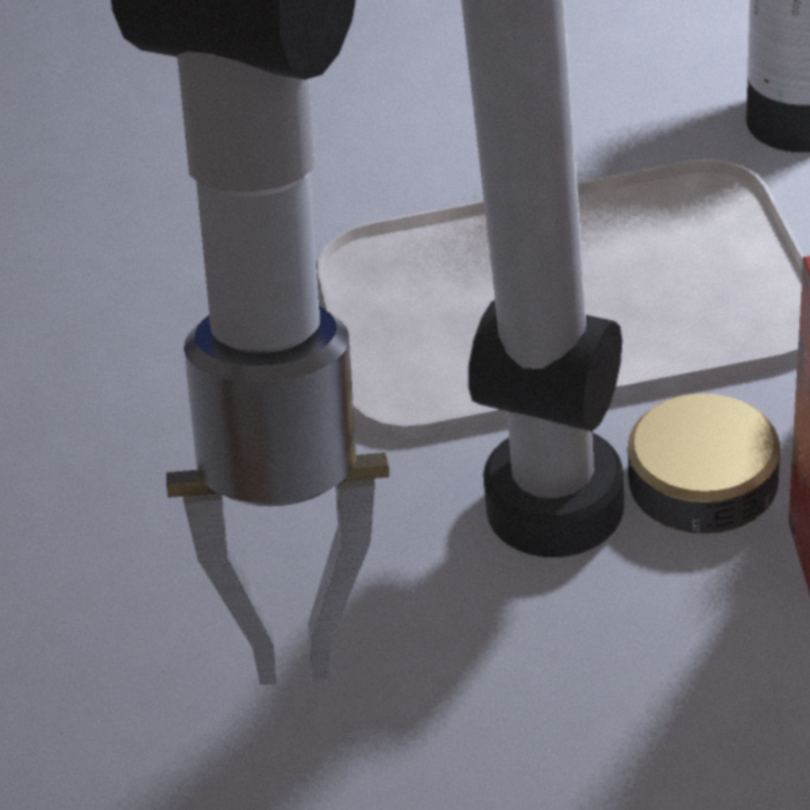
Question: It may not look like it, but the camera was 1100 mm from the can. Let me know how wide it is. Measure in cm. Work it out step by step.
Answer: Depth ≈ 110.0 cm (from the question)
Opposite edges: (628, 464), (779, 464)
Span in pixels = 779 − 628 = 151 px
Focal length ≈ 1970 px
Actual span = depth × span in pixels ÷ focal length = 110.0 × 151 ÷ 1970 = 8.4 cm
